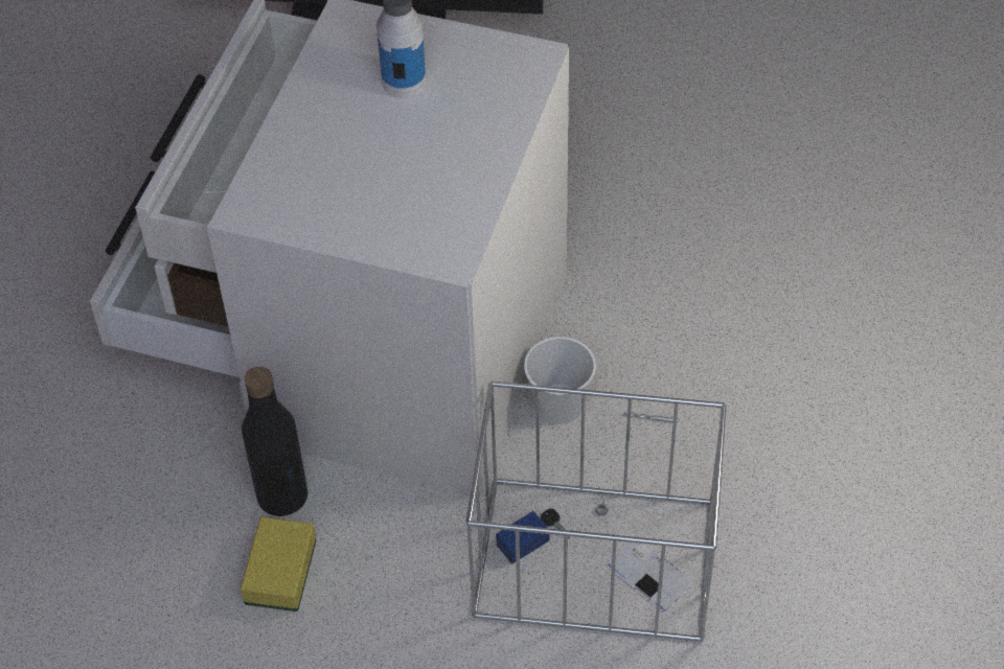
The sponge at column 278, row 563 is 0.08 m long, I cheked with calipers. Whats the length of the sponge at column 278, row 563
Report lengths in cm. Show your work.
Actual size = 8.0 cm (given)
No estimate is needed, so the answer is 8.0 cm.
